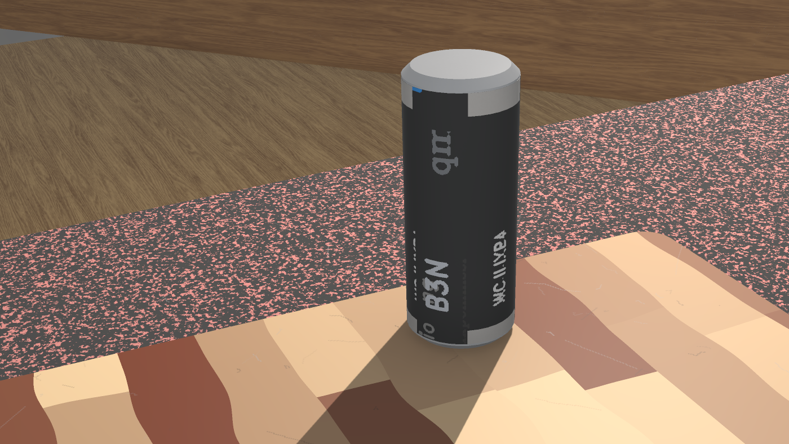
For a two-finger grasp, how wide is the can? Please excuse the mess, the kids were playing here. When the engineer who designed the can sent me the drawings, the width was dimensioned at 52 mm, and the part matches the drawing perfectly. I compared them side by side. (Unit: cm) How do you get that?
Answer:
Physical span = 5.2 cm (your figure)
So the width is 5.2 cm.
